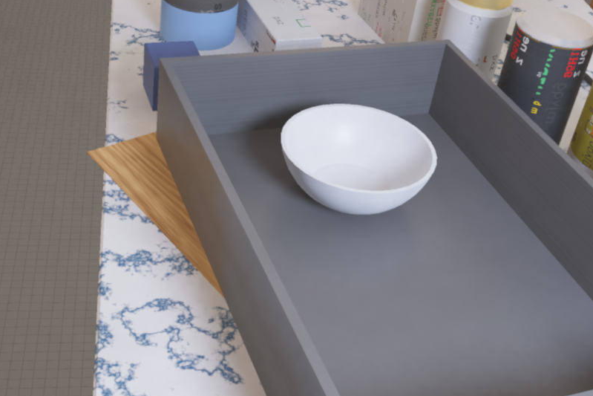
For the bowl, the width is 118 mm.
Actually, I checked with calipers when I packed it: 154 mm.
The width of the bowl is 154 mm.
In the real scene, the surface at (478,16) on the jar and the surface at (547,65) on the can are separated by 131 mm, point to point.
